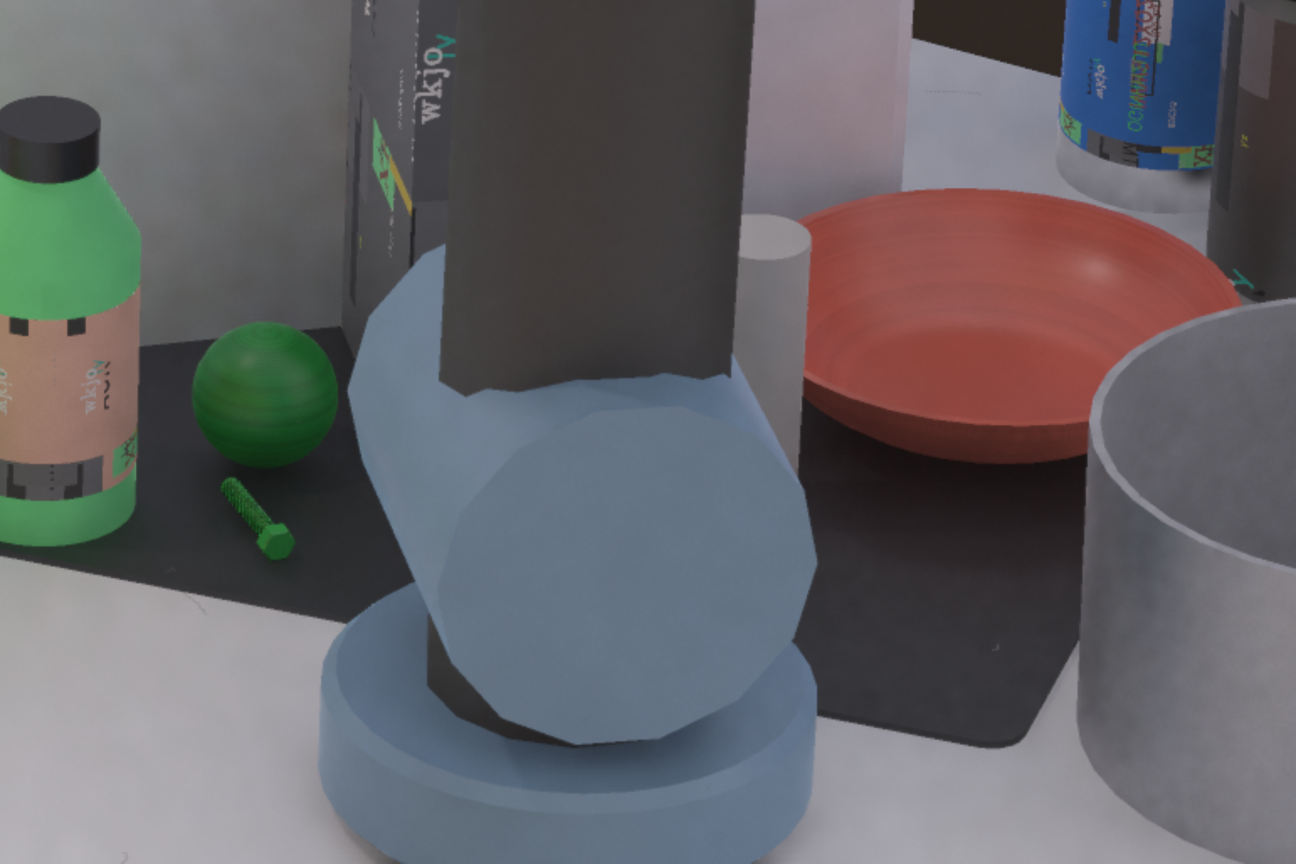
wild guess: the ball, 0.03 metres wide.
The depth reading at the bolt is 2.8 metres.
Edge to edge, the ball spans 0.04 metres.
